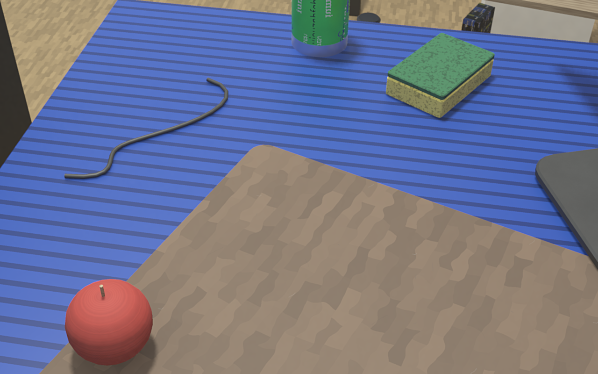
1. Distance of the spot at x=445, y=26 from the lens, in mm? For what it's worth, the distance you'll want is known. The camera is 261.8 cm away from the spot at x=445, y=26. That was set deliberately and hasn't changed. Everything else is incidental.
2618 mm
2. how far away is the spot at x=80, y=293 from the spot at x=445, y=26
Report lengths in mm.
around 2225 mm
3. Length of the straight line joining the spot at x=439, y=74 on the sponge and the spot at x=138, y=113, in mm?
around 312 mm
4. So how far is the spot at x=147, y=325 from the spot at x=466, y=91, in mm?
around 441 mm
